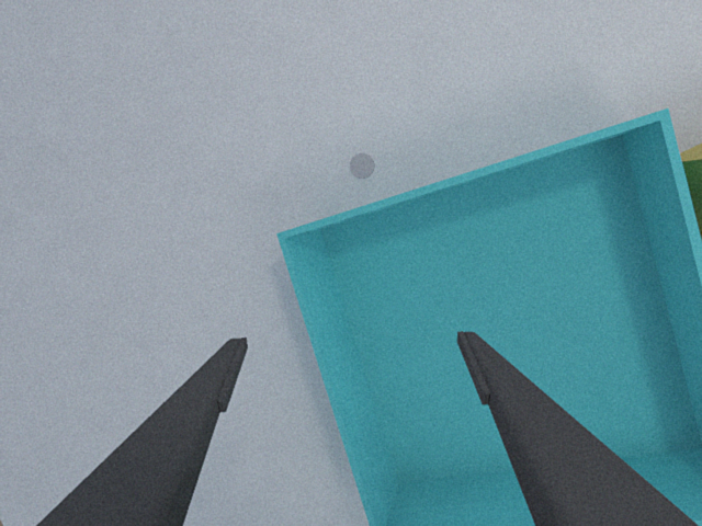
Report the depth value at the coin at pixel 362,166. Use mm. about 408 millimeters
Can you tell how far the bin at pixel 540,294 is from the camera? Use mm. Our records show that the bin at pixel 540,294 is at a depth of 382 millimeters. 382 millimeters
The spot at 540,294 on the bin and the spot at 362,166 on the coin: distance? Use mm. about 187 millimeters
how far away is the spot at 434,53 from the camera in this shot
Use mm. about 378 millimeters
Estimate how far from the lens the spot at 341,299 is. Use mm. about 431 millimeters
